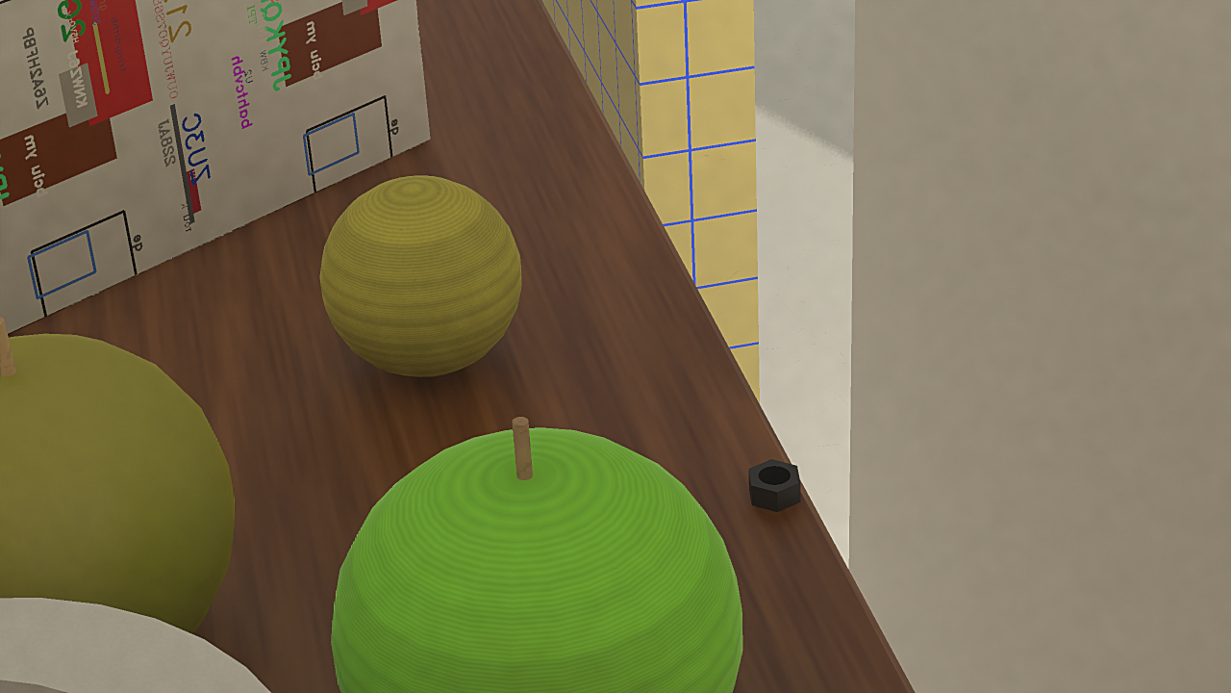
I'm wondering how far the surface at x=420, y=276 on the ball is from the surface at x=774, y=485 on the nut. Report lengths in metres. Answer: A string stretched from the surface at x=774, y=485 on the nut to the surface at x=420, y=276 on the ball would measure 0.084 metres.
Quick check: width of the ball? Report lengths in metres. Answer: The width of the ball is 0.042 metres.
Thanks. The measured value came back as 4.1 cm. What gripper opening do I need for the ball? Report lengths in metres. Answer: Measured across, the ball comes to 0.041 metres.
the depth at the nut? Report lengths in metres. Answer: The distance between the lens and the nut is 0.427 metres.
